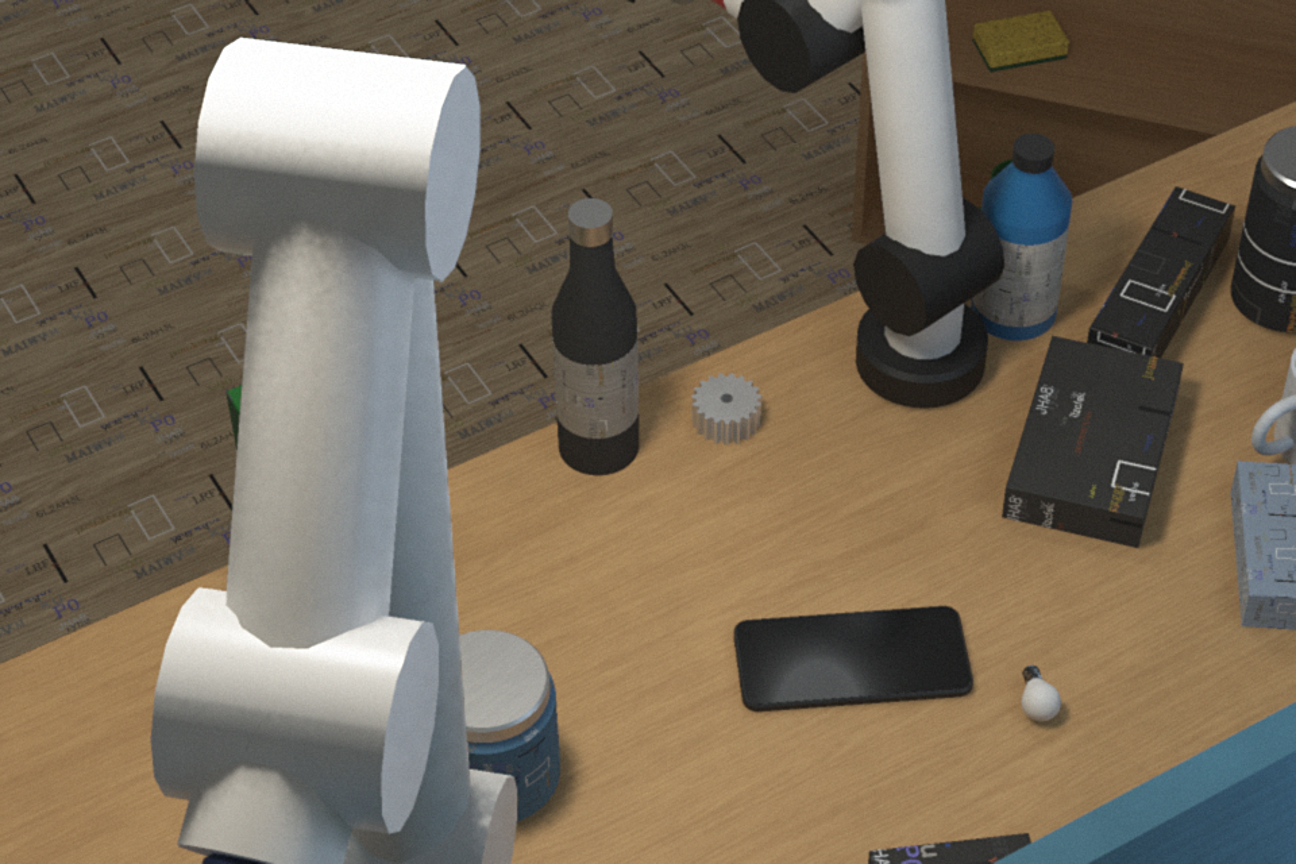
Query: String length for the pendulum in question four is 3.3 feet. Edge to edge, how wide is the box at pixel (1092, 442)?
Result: roughly 0.3 feet
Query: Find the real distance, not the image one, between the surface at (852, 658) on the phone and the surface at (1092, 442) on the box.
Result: They're about 0.8 feet apart.
